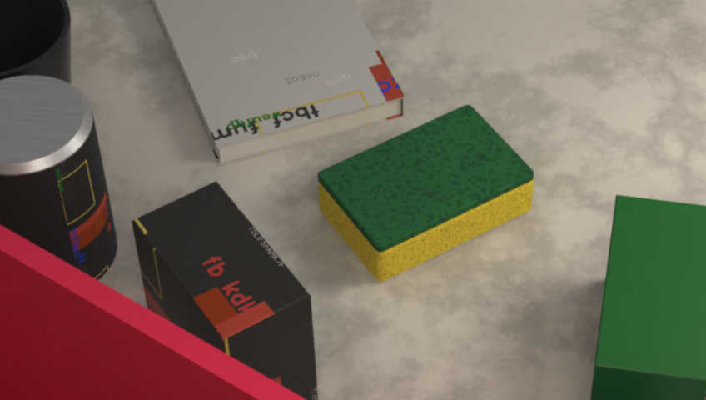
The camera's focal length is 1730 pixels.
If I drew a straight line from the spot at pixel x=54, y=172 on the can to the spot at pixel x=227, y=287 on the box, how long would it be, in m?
approximately 0.12 m

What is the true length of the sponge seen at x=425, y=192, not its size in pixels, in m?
approximately 0.11 m

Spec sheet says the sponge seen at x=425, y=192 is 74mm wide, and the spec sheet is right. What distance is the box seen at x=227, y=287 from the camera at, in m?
approximately 0.846 m

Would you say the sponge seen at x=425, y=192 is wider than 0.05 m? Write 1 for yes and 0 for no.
1

